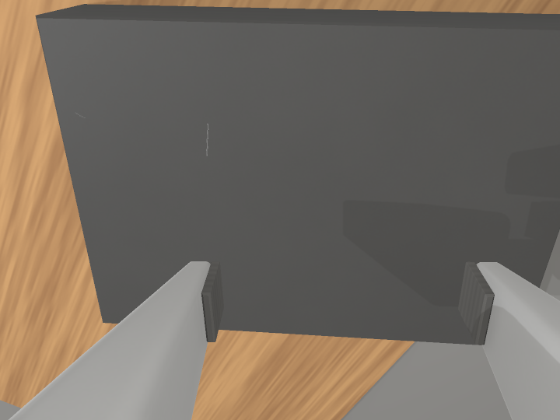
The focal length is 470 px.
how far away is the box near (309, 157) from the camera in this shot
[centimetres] Somewhere near 18.5 centimetres.
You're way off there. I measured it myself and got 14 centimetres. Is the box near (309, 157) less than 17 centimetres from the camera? Yes.
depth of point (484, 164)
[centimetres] 13.7 centimetres.
